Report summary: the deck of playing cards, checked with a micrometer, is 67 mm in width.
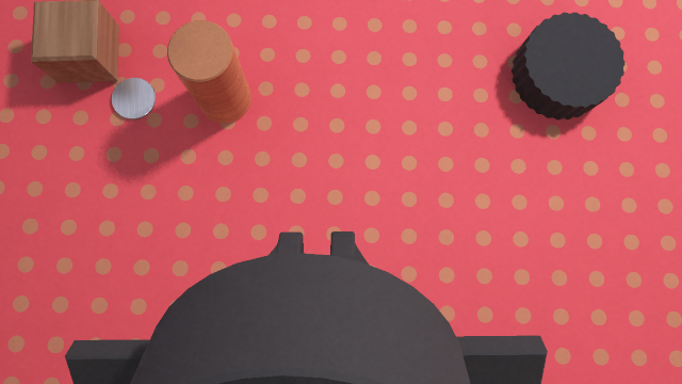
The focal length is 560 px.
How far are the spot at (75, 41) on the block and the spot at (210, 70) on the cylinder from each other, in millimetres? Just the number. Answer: 71
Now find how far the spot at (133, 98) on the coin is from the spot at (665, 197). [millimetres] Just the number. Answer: 245
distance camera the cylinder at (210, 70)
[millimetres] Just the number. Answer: 205
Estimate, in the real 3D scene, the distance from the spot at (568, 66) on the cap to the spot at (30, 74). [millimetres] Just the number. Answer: 242
